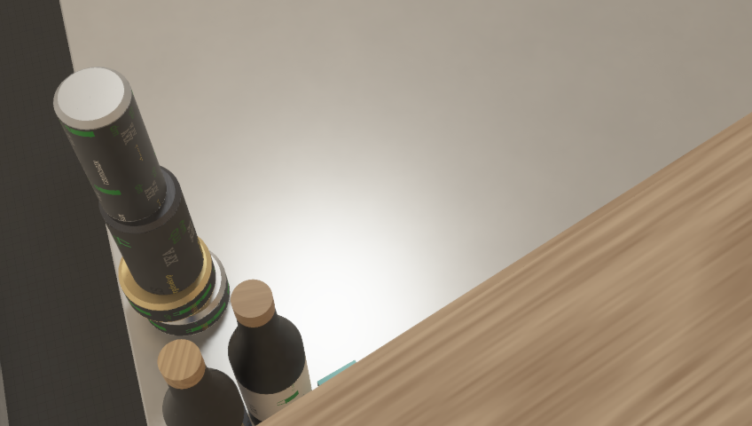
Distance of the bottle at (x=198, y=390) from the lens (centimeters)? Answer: 68.4cm.
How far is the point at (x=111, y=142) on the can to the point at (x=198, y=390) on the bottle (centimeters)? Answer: 18.3cm.
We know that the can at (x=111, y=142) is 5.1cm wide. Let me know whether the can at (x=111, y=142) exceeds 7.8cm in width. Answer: No.
